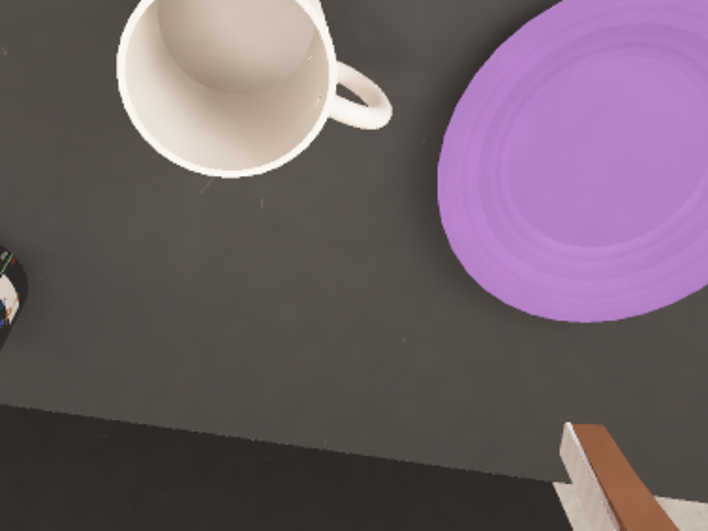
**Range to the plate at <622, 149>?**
Roughly 450 millimetres.

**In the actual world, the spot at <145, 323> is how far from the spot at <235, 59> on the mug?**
Roughly 183 millimetres.

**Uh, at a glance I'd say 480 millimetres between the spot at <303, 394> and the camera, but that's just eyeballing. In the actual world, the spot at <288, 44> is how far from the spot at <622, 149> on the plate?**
Roughly 205 millimetres.

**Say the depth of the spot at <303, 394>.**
Roughly 525 millimetres.

